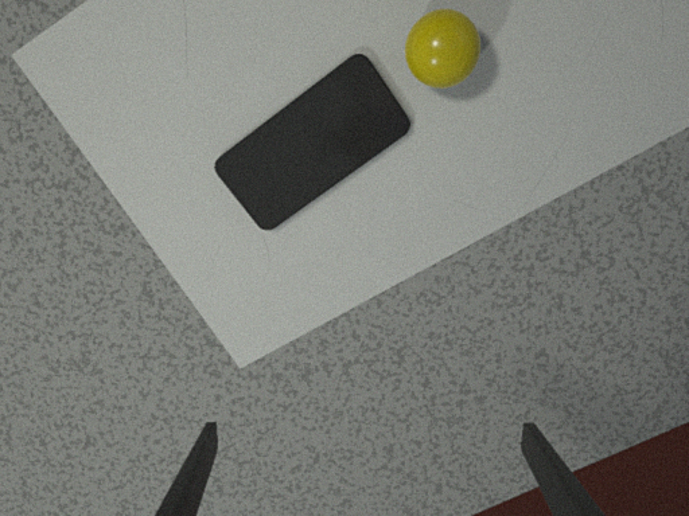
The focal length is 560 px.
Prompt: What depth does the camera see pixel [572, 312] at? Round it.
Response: 47 cm

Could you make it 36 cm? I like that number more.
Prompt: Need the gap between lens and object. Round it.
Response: 47 cm

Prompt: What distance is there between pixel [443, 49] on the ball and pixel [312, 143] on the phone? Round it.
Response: 12 cm

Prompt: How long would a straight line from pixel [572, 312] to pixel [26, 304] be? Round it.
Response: 46 cm

